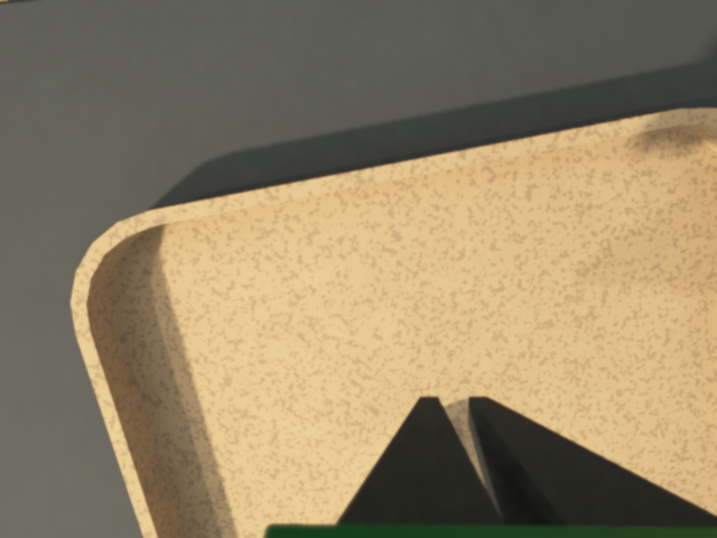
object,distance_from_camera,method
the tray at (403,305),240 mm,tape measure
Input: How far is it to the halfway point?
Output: 120 mm
